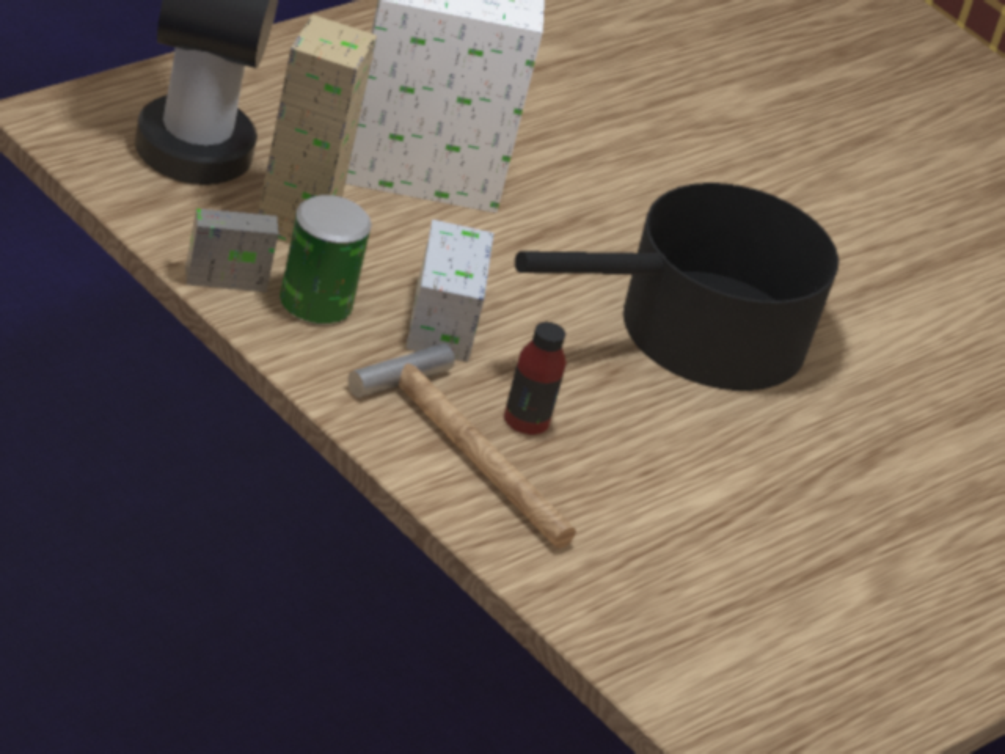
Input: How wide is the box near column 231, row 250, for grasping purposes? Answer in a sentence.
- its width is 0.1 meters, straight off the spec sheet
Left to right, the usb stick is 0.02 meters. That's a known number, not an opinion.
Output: The true width of the box near column 231, row 250 is 0.1 meters.
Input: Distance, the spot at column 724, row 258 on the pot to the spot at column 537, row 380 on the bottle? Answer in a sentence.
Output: Measured in 3D, the distance from the spot at column 724, row 258 on the pot to the spot at column 537, row 380 on the bottle is 0.46 meters.
